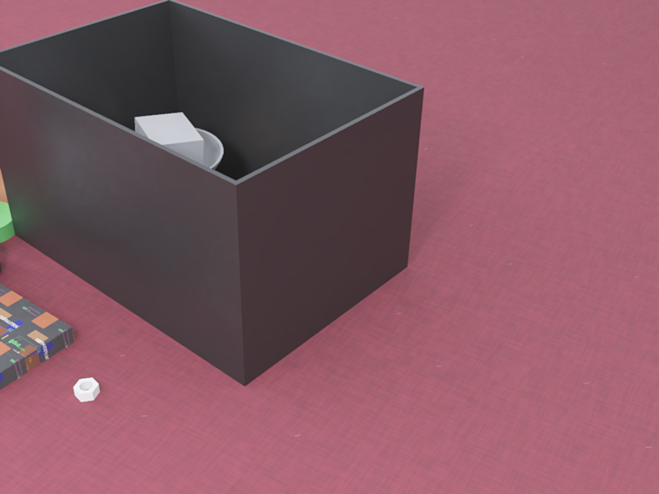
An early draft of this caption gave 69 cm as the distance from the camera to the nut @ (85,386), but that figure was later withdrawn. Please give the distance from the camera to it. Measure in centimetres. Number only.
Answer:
79.8
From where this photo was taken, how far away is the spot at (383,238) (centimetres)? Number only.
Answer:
90.4
